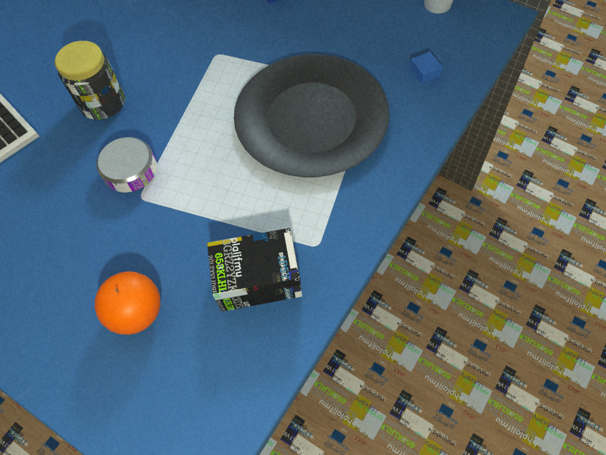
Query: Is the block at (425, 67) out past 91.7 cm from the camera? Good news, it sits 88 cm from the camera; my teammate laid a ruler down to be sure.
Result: no
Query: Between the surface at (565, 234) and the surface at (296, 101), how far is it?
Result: 86.2 cm
